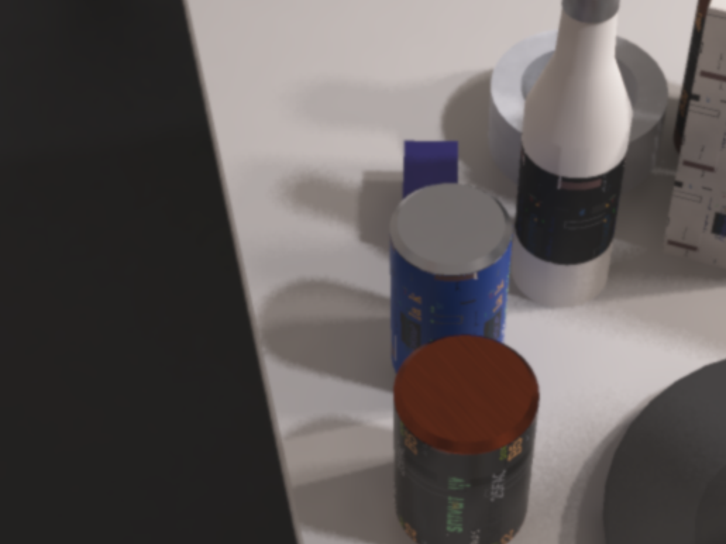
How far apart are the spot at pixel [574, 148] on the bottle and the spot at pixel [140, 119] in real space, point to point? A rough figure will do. Somewhere around 116 cm.
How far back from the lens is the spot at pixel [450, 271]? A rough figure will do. Approximately 83 cm.
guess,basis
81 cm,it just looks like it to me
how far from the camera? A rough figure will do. Looks like 83 cm.
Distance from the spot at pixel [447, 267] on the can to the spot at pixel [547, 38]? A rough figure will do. About 28 cm.
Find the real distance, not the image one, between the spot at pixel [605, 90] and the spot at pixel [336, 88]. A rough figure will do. They're about 29 cm apart.
